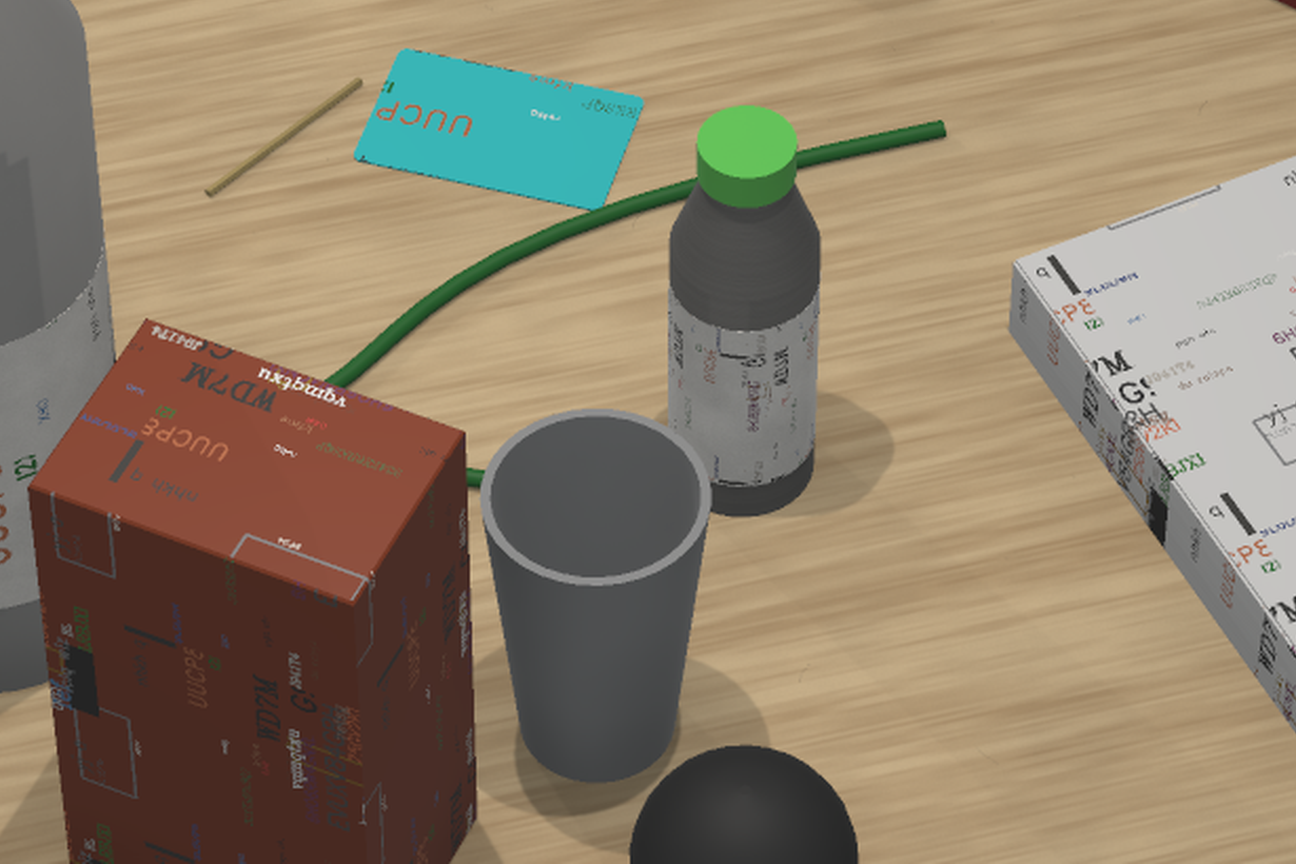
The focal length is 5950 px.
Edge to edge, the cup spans 0.06m.
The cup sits 1.73m from the camera.
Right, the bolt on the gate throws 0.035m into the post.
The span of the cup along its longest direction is 0.12m.
